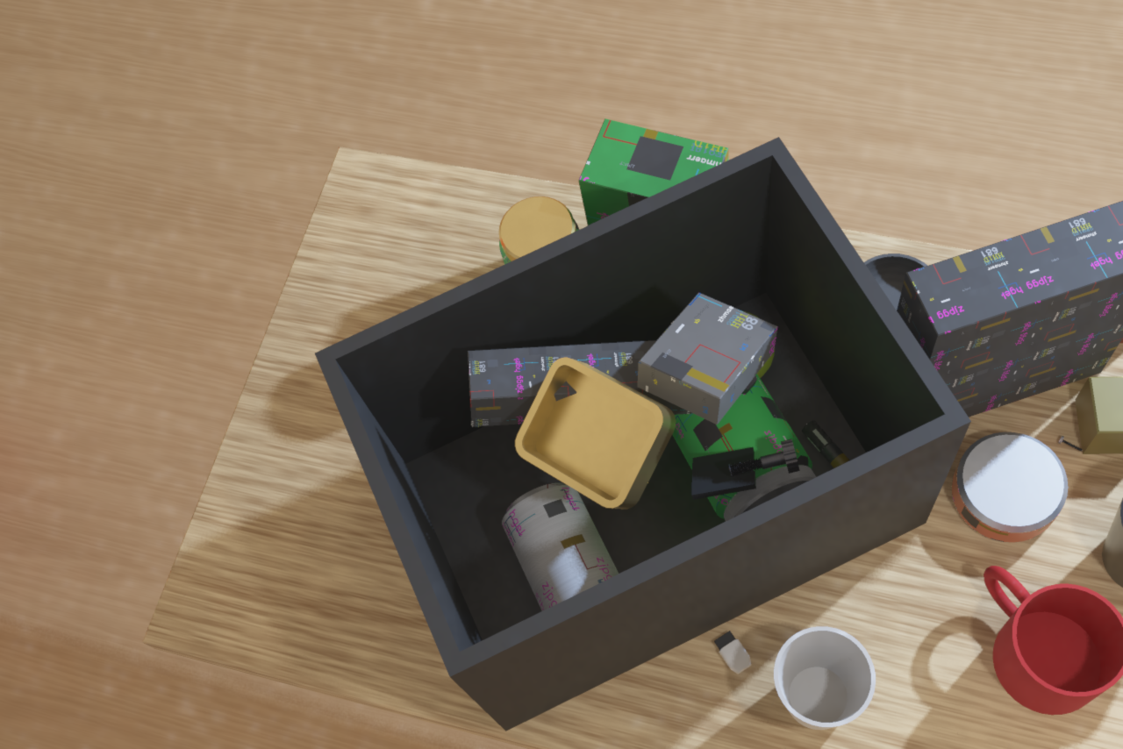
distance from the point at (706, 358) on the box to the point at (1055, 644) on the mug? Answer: 364 mm
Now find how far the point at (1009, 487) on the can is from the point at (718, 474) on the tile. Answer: 249 mm
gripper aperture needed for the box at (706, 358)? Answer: 72 mm
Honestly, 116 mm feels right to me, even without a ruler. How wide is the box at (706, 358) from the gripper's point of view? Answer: 72 mm
